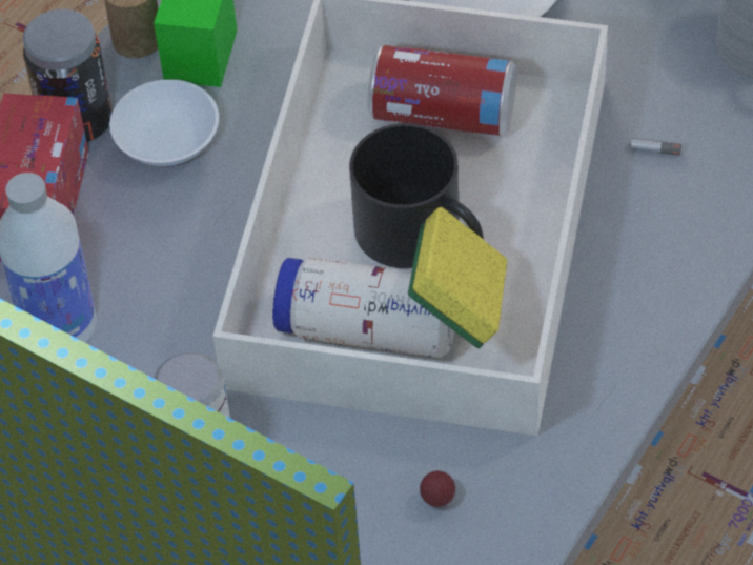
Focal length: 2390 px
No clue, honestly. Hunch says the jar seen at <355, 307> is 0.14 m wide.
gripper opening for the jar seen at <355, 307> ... 0.07 m
